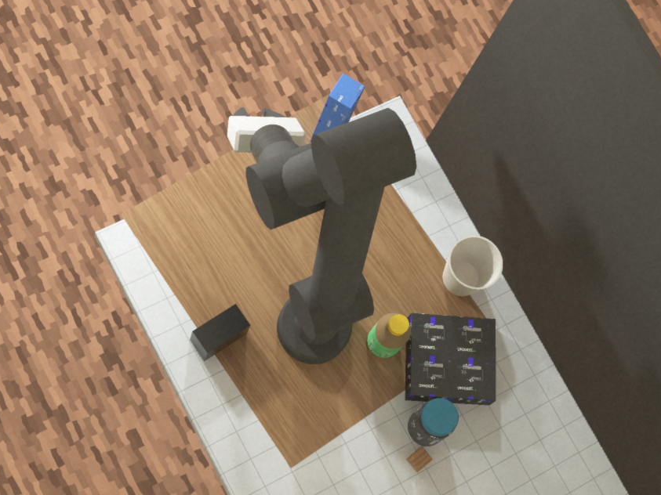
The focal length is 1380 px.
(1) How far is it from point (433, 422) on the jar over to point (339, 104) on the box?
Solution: 0.5 m.
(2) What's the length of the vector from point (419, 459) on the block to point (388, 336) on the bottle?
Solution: 0.2 m.
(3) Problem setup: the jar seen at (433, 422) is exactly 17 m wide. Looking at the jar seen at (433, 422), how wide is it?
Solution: That 17 m doesn't fit this picture. I'd estimate 0.06 m.
